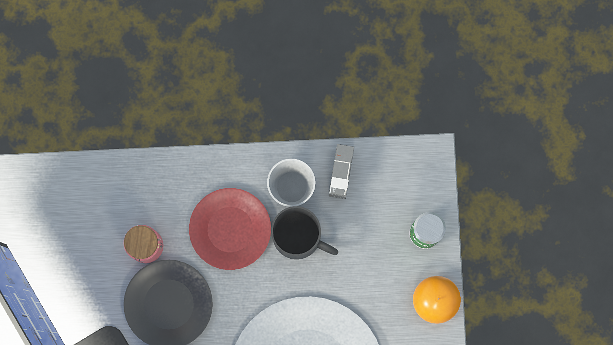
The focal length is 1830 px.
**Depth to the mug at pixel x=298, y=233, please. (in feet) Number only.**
10.3

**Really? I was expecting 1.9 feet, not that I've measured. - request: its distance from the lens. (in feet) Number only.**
10.3

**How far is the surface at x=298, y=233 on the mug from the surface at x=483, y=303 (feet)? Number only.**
2.4

